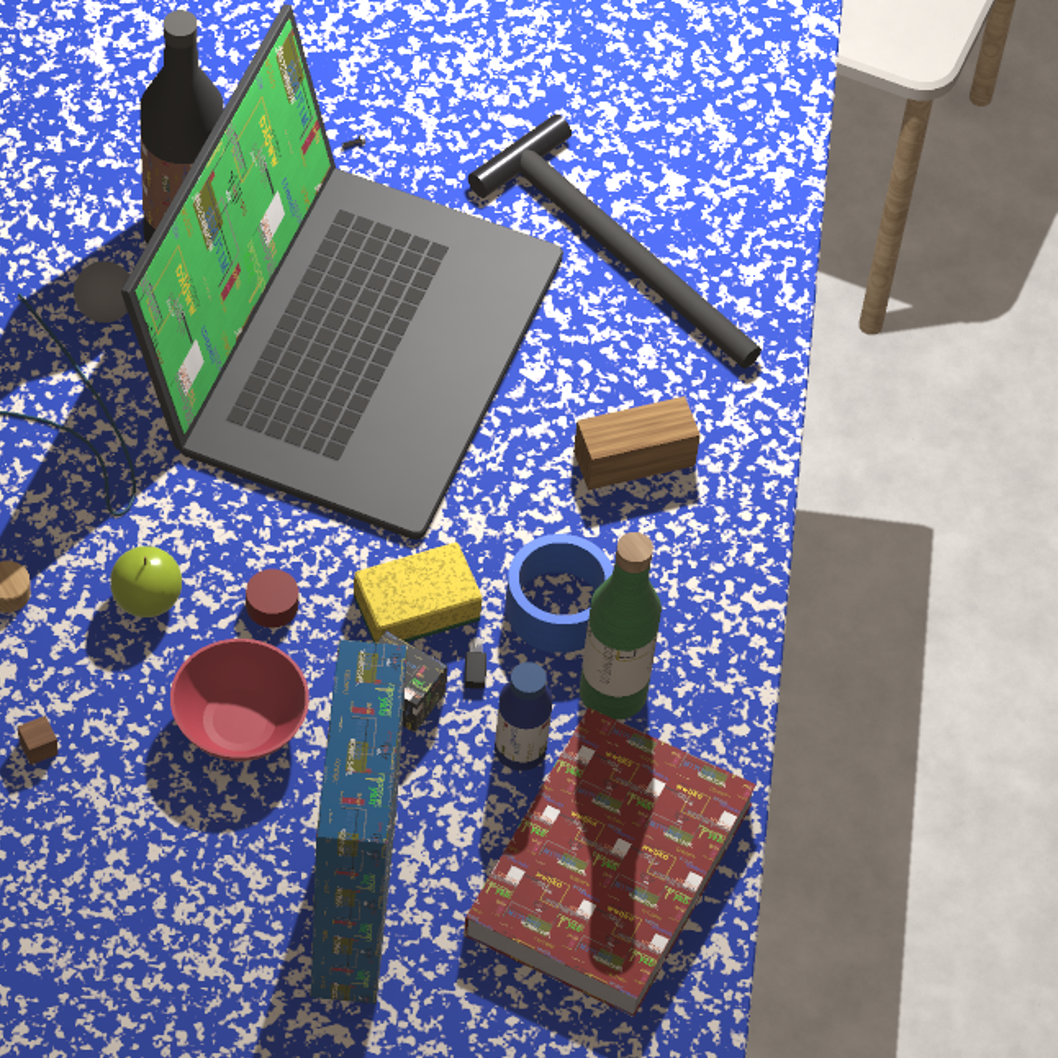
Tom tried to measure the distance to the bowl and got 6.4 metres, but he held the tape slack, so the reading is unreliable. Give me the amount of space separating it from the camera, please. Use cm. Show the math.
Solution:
Physical size ≈ 11.2 cm
Opposite edges: (194, 654), (285, 744)
Apparent size = √((285 − 194)² + (744 − 654)²) = 128 px
Focal length ≈ 4170 px
Depth = focal length × physical size ÷ apparent size = 4170 × 11.2 ÷ 128 = 364.9 cm
